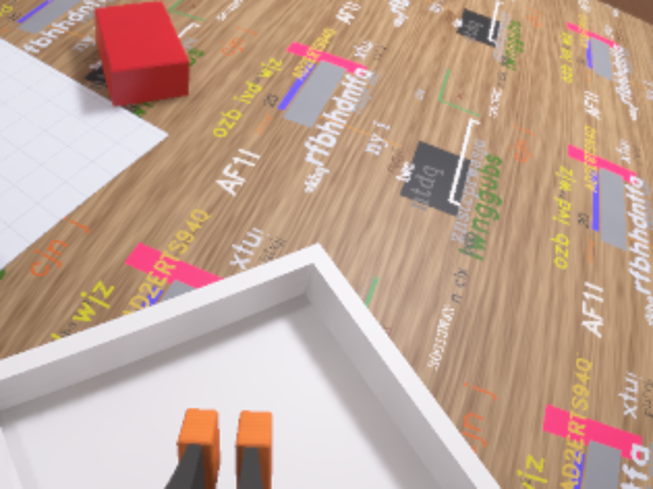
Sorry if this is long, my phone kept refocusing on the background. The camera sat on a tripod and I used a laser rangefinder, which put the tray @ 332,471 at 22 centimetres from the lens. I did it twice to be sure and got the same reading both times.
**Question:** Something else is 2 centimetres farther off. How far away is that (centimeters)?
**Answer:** 24 centimetres

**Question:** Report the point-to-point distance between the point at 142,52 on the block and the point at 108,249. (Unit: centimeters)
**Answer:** 12.3 centimetres

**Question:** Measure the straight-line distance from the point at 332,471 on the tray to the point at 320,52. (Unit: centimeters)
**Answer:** 27.7 centimetres

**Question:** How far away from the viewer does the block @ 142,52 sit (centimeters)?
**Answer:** 32.2 centimetres

